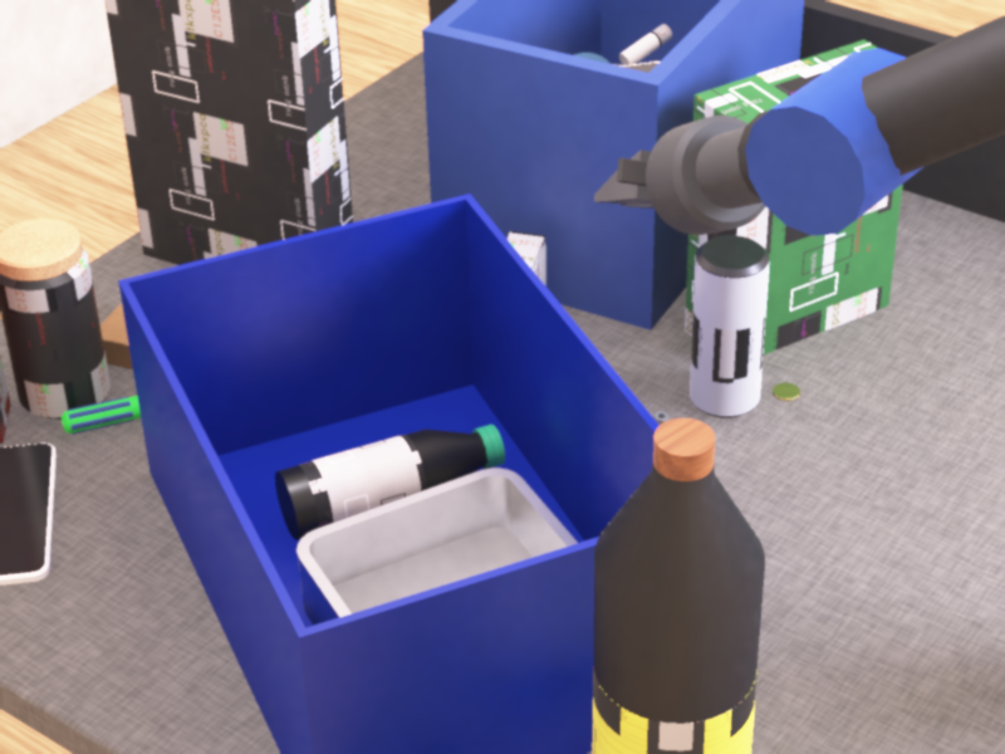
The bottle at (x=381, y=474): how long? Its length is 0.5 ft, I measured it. 0.5 ft
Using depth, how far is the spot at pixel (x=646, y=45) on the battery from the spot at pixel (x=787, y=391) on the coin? 1.1 ft
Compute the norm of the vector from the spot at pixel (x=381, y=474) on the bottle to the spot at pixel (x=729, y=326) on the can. 0.8 ft
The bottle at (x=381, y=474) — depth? 4.2 ft
